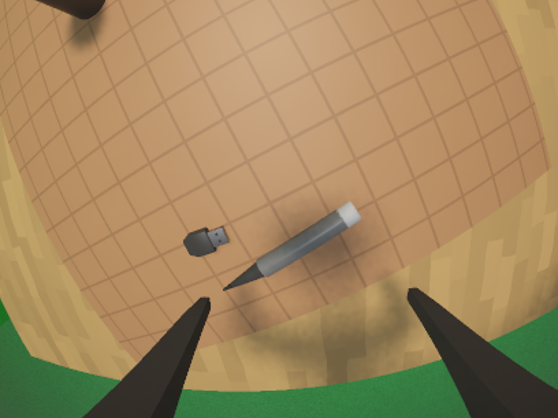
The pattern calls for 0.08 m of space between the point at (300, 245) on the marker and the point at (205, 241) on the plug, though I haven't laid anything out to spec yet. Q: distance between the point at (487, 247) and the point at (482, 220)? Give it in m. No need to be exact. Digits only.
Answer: 0.03
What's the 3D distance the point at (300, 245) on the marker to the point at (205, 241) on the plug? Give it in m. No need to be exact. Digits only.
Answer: 0.06
